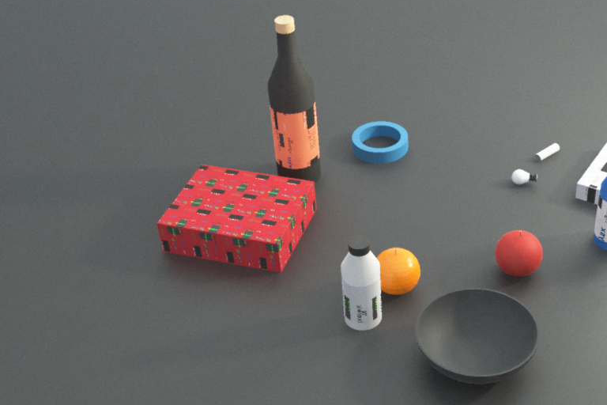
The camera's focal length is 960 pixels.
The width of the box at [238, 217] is 22 centimetres.
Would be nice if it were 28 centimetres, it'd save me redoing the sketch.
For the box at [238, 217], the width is 22 centimetres.
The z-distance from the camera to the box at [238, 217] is 151 centimetres.
